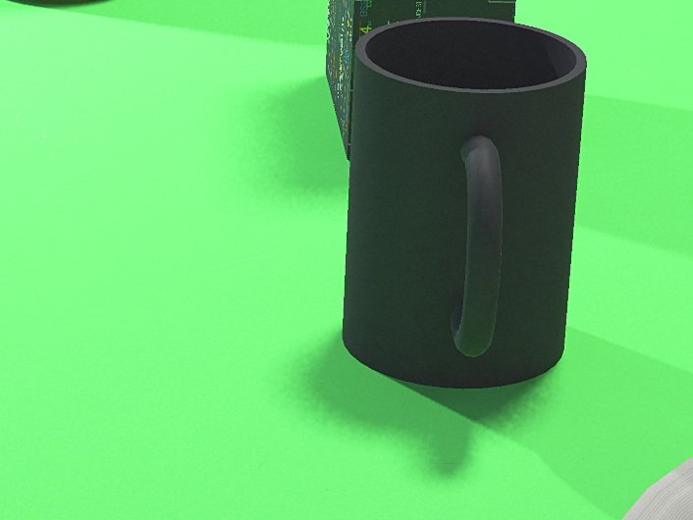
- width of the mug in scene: 7 centimeters
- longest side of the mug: 12 centimeters
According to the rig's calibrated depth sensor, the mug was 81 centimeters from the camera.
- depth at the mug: 81 centimeters
